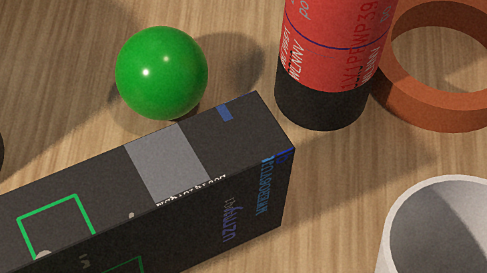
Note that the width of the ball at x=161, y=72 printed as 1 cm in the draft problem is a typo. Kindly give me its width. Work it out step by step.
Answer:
Depth ≈ 43.5 cm
Edge pixels: (115, 73), (207, 73)
Size in the image = 207 - 115 = 92 px
Focal length ≈ 740 px
Physical size = depth × size in the image / focal length = 43.5 × 92 / 740 = 5.4 cm
